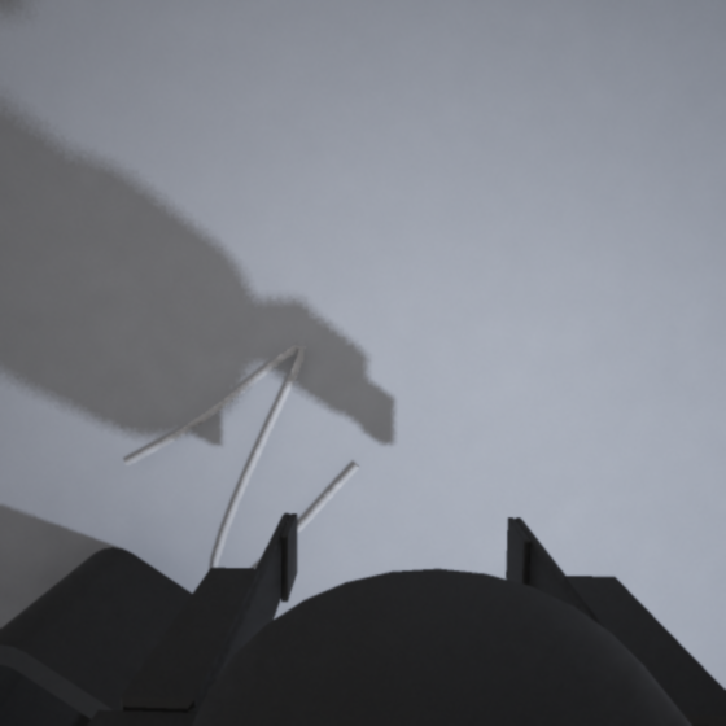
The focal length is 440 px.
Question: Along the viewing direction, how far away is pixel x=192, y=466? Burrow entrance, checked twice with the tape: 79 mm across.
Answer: 239 mm

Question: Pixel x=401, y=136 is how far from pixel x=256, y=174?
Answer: 78 mm

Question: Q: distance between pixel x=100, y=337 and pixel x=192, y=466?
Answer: 84 mm

